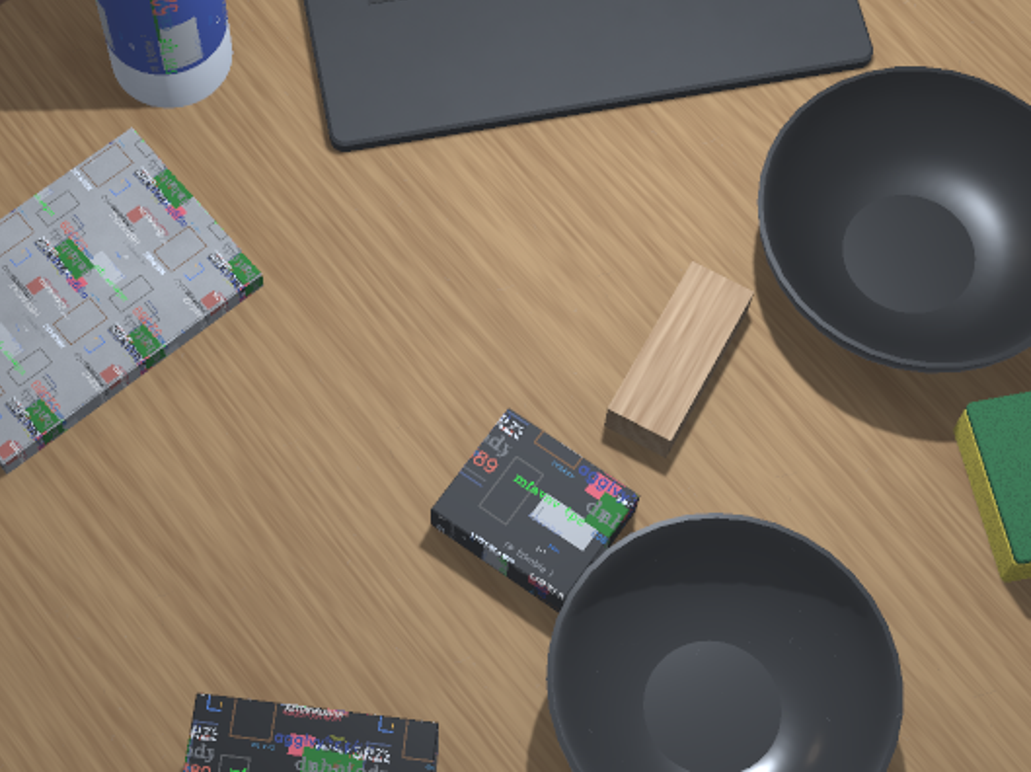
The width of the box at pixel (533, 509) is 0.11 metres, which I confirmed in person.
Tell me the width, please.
Using the given value, 0.11 metres.
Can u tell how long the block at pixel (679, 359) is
0.13 metres end to end.
